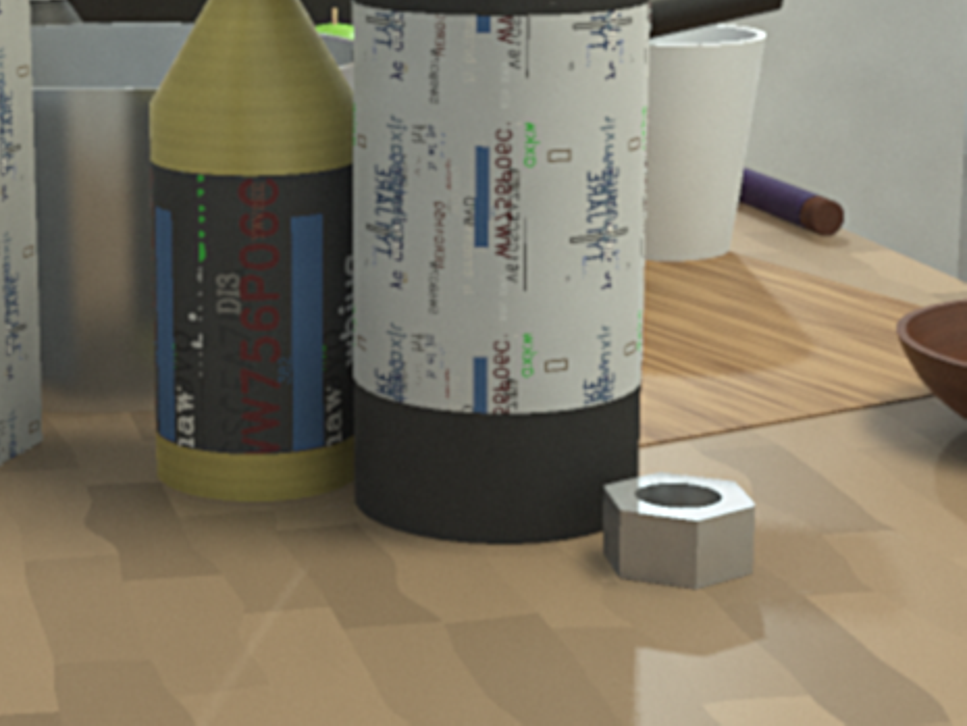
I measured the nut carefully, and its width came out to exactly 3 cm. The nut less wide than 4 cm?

yep

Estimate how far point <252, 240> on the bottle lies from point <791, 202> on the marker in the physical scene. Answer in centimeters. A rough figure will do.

36 cm

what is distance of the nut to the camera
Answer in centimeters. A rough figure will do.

47 cm

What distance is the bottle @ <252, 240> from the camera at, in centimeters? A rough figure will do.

52 cm

